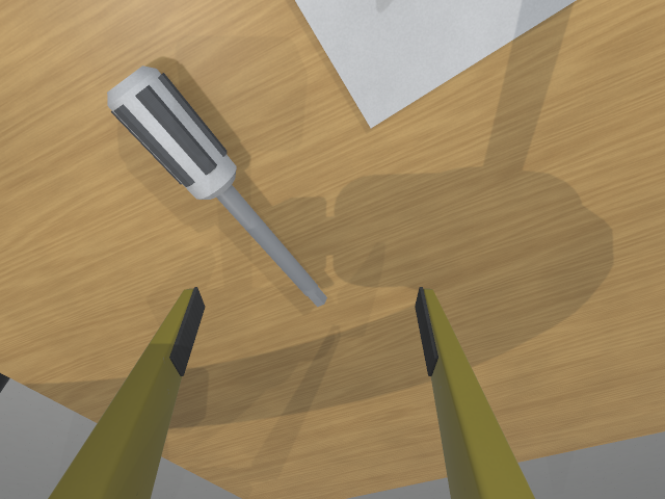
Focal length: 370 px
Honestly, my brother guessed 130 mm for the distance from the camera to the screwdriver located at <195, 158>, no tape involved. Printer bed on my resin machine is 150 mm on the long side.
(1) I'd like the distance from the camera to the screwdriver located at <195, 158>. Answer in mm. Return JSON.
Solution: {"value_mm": 132}
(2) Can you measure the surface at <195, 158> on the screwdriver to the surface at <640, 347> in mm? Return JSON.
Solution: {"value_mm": 309}
